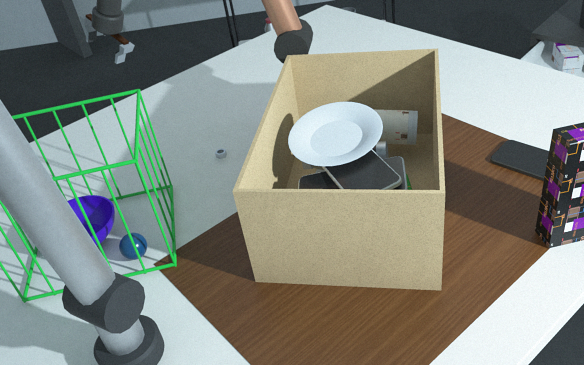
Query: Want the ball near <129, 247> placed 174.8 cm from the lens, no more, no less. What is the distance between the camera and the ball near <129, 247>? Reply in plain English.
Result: The range from the camera to the ball near <129, 247> is 85.9 cm.
